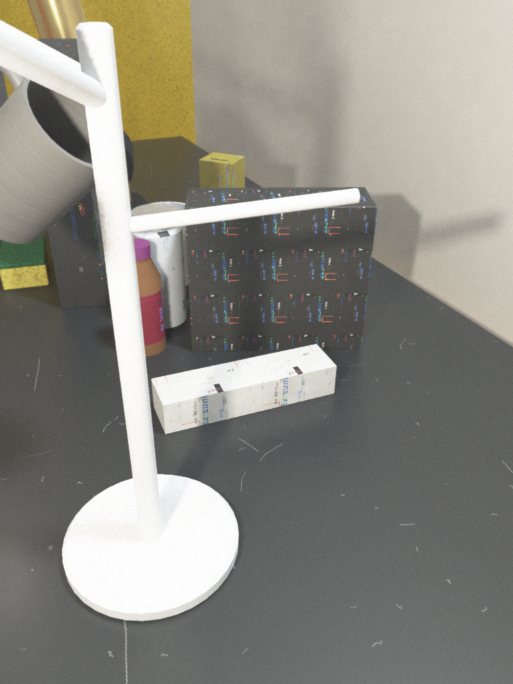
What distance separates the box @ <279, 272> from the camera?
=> ~66 cm.
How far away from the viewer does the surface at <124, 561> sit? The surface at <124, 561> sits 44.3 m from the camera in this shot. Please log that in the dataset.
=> It looks closer to 44.3 cm, so I'd double-check that 44.3 m.
